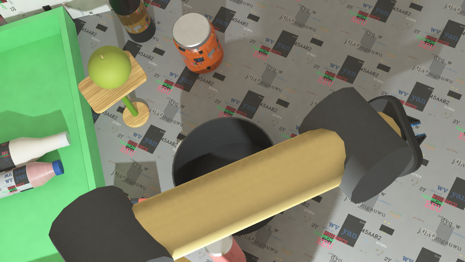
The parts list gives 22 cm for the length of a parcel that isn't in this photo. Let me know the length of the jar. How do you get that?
Distance ≈ 193.2 cm
Endpoints: (183, 15), (211, 71)
Size in pixels = √((211 - 183)² + (71 - 15)²) = 63 px
Focal length ≈ 960 px
Physical size = distance · size in pixels / focal length = 193.2 · 63 / 960 = 12.7 cm
